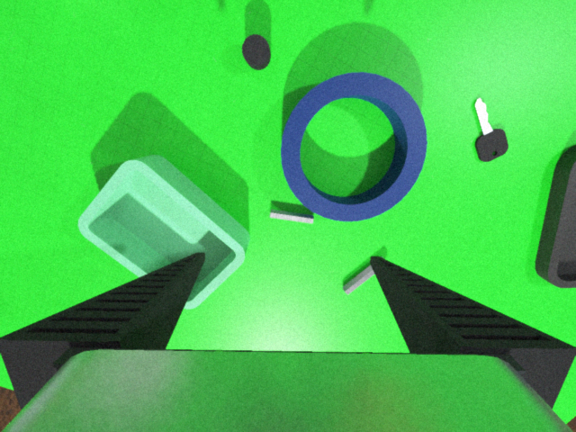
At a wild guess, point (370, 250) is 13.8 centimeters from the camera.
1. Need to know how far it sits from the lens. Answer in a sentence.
It's roughly 24.8 centimeters from the lens.
